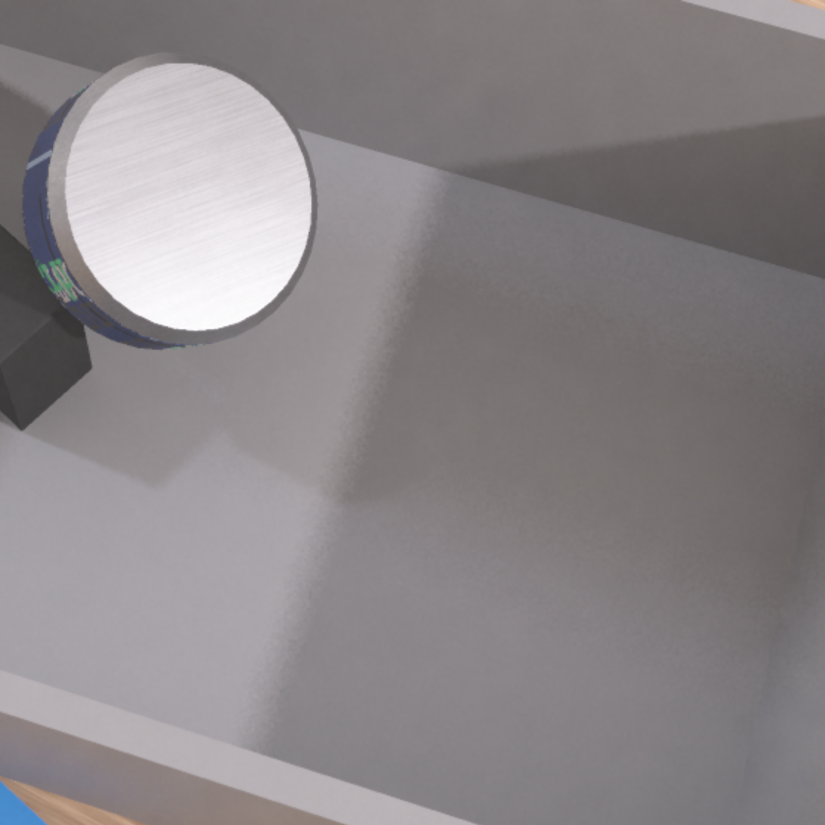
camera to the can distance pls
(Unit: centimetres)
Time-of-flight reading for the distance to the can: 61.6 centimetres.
61.6 centimetres
